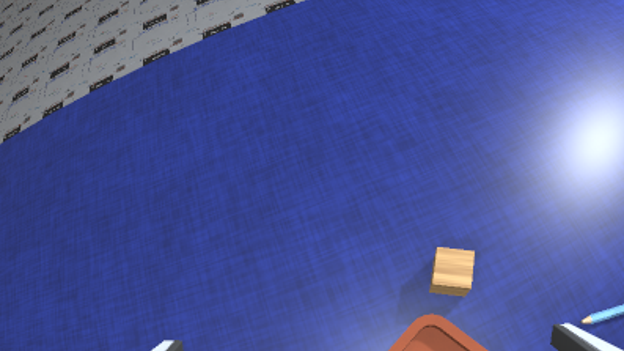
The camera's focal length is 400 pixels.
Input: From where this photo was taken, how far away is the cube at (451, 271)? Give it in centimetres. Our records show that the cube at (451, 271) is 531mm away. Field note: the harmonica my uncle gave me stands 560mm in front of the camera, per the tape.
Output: 53.1
